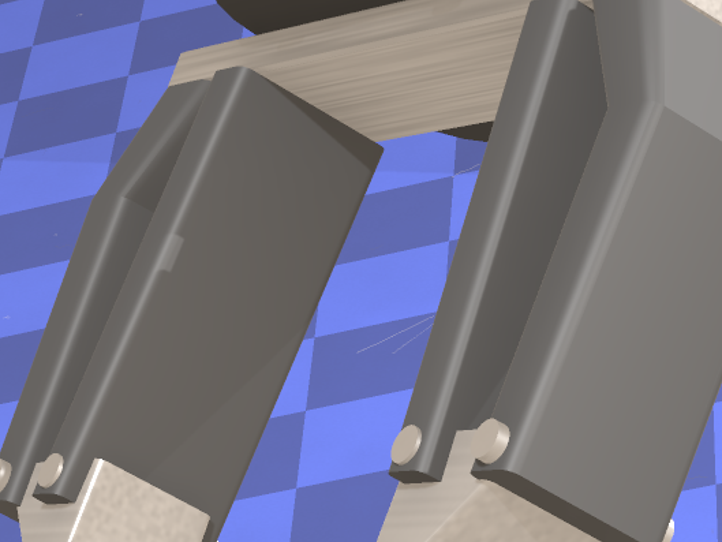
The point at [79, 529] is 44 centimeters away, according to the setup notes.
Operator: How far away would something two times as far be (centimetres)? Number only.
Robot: 88
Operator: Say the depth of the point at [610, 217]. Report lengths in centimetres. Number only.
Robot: 38
